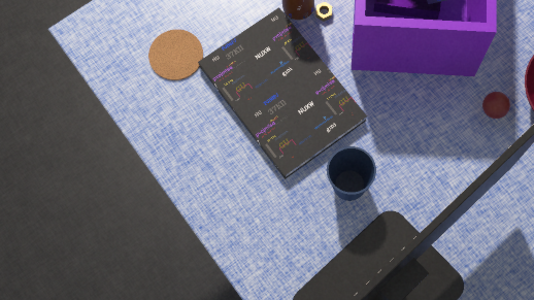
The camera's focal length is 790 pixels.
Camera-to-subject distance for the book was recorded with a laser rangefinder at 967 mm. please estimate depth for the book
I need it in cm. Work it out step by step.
Distance = 96.7 cm, as given
There's nothing to calculate: the depth is 96.7 cm.
